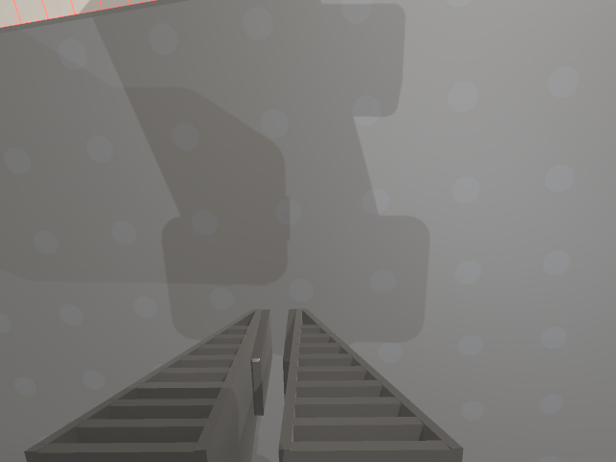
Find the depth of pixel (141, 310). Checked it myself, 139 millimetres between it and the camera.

139 millimetres.

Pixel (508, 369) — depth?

139 millimetres.

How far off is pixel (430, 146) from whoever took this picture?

118 millimetres.

